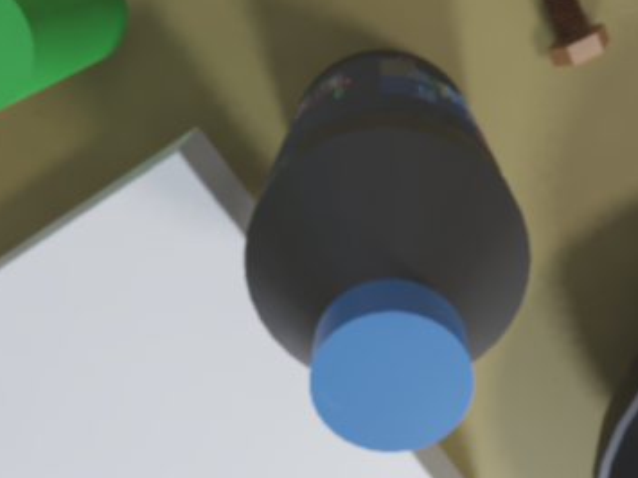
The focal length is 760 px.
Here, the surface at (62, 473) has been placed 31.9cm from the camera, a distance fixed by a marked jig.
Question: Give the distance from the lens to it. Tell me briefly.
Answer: The surface at (62, 473) is at a depth of 31.9cm.

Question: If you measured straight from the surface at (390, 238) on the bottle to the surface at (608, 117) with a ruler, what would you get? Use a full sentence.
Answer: The straight-line distance between the surface at (390, 238) on the bottle and the surface at (608, 117) is 16.5cm.

